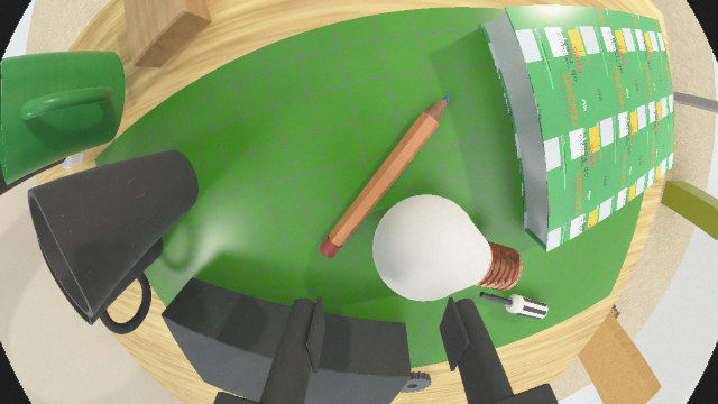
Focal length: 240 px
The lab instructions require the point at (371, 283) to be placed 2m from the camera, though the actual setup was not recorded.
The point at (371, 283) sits 0.16m from the camera.
